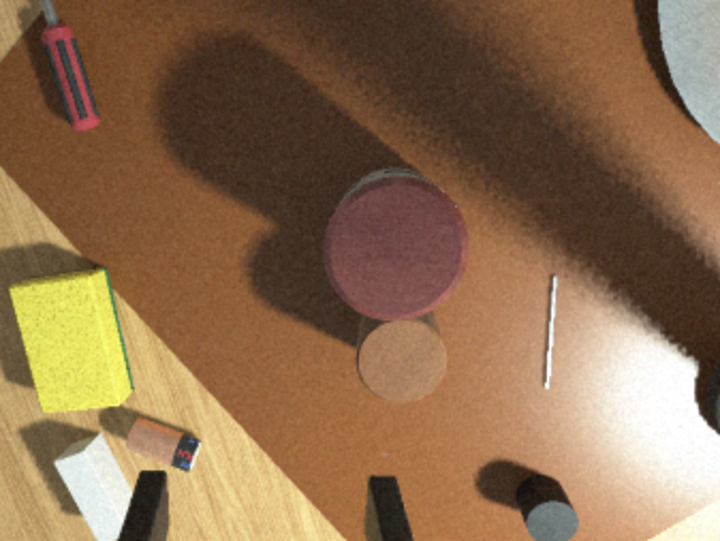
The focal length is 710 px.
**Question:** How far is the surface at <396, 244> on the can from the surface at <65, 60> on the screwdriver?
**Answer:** 0.245 metres.

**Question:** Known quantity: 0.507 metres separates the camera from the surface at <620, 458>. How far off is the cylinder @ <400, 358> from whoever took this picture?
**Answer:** 0.416 metres.

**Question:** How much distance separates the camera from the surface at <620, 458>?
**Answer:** 0.507 metres.

